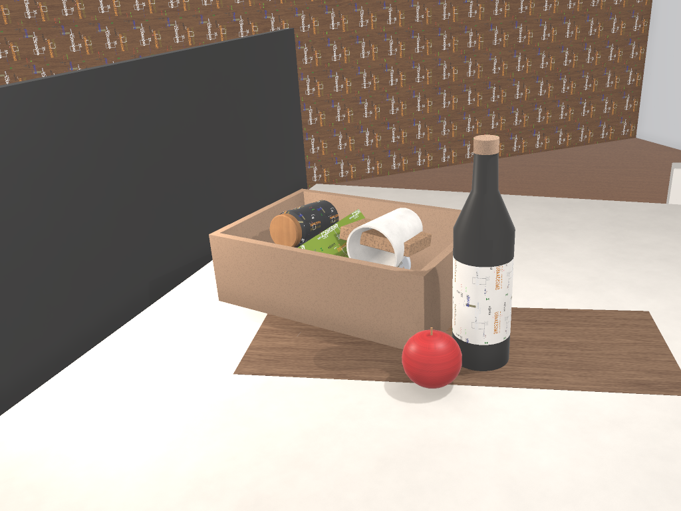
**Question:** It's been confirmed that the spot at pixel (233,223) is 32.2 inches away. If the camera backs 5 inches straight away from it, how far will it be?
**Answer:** 37.2 inches

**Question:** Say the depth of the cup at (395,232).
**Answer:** 28.6 inches

